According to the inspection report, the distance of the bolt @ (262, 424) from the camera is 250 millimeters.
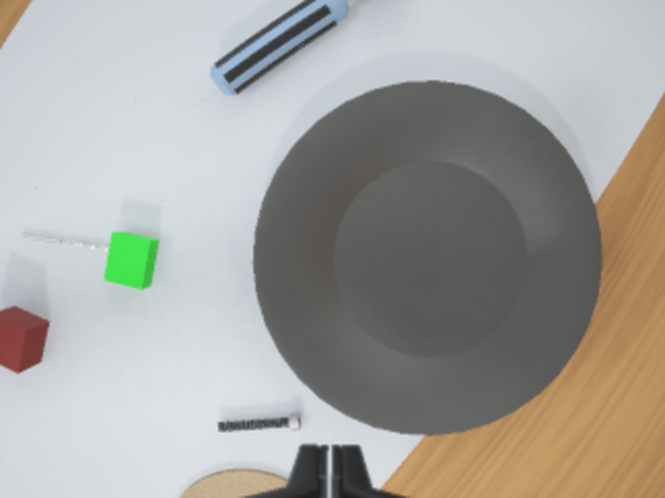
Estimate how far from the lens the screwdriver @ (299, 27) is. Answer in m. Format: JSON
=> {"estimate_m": 0.228}
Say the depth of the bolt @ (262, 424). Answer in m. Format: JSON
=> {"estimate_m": 0.25}
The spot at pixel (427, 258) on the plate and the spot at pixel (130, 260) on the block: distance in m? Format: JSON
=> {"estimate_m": 0.142}
